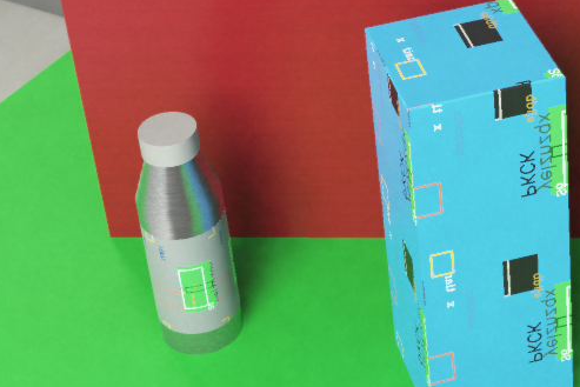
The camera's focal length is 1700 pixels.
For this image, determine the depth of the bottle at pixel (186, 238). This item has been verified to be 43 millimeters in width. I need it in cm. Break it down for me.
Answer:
Real span: about 4.3 cm (your figure)
Edge pixels: (144, 240), (227, 225)
Span in the image = sqrt((227 - 144)^2 + (240 - 225)^2) = 84 px
Distance = focal length * real span / span in the image = 1700 * 4.3 / 84 = 87.0 cm
